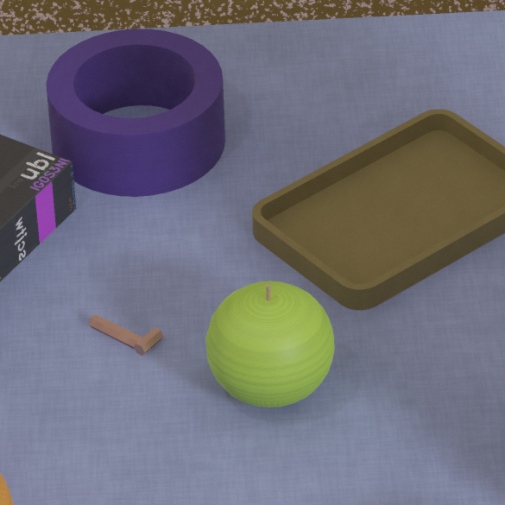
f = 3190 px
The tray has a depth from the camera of 1.94 metres.
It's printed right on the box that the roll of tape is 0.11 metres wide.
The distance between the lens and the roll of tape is 1.99 metres.
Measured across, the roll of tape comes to 0.11 metres.
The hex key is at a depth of 1.91 metres.
